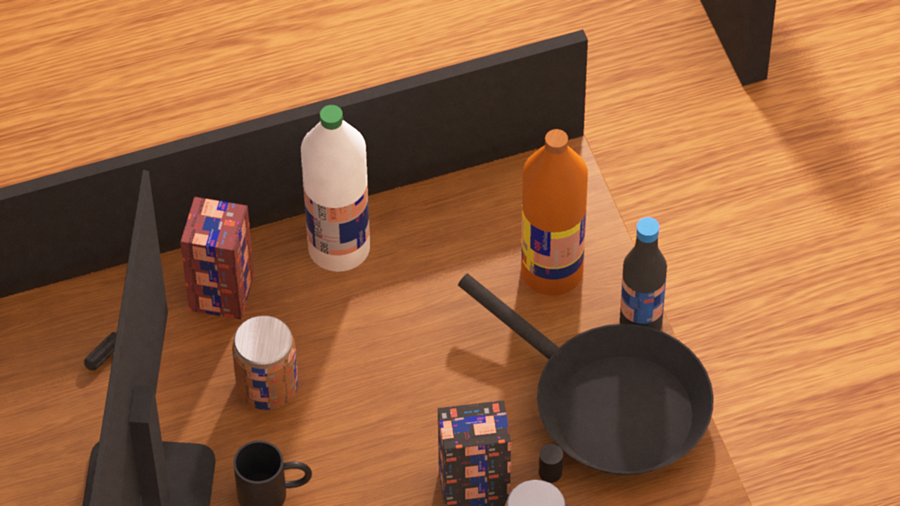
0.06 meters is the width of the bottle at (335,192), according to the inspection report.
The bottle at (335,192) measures 0.06 meters across.
